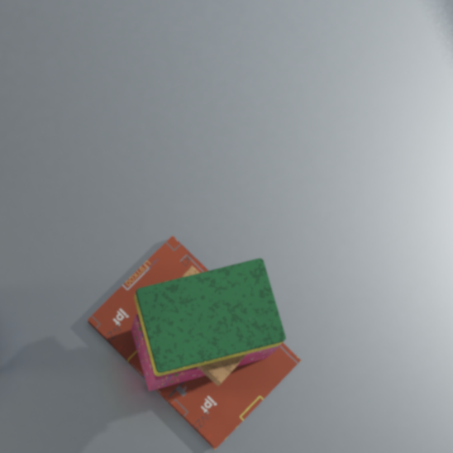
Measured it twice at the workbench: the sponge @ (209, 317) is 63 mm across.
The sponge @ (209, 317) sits 981 mm from the camera.
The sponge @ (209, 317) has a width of 63 mm.
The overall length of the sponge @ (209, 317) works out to 96 mm.
